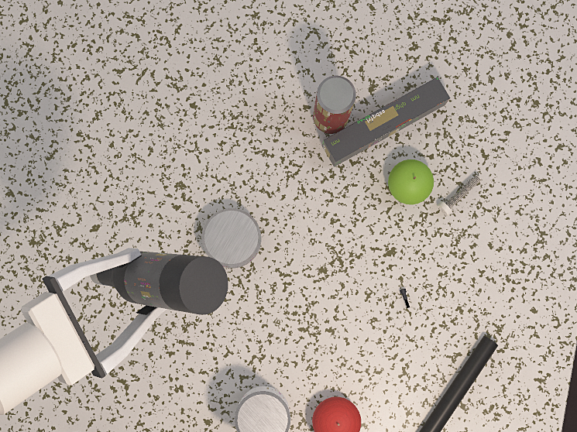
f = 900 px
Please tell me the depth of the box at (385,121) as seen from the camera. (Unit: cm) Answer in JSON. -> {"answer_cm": 129.7}
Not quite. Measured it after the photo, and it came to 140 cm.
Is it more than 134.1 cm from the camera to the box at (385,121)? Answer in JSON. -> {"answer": true}
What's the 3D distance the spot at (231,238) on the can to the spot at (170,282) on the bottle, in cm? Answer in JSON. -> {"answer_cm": 39.7}
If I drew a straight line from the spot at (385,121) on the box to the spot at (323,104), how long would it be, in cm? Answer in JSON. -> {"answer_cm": 14}
